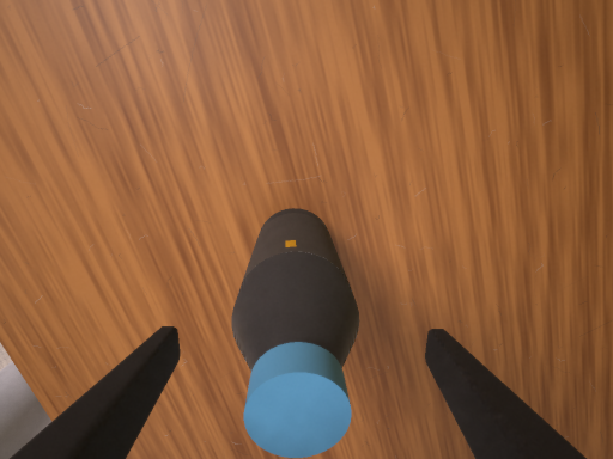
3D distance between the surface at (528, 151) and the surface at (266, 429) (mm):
240
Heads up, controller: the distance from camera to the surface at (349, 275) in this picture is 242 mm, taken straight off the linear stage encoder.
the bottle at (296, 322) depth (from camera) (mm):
105
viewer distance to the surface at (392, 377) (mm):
270
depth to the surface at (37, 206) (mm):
217
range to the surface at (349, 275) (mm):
242
